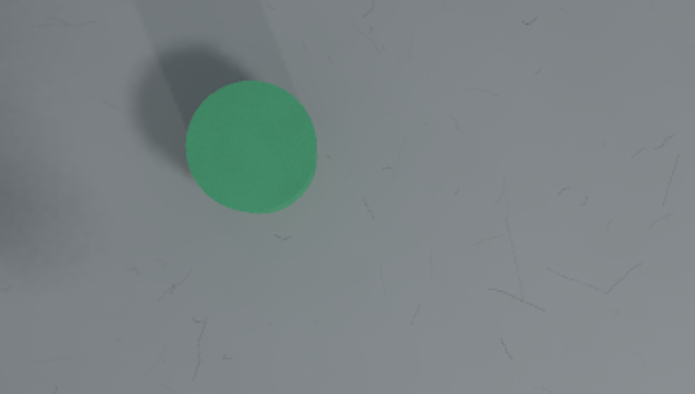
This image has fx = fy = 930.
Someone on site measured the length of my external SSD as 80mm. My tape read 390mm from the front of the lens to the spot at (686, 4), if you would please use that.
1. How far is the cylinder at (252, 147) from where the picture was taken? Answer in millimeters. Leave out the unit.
334
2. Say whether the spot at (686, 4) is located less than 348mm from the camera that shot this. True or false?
false
